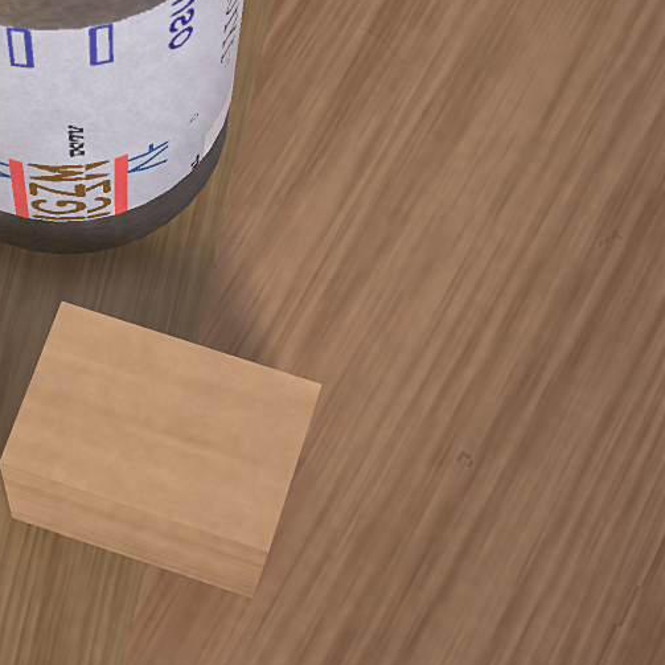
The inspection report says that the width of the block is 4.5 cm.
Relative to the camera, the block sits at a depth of 26.5 cm.
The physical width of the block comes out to 4.5 cm.
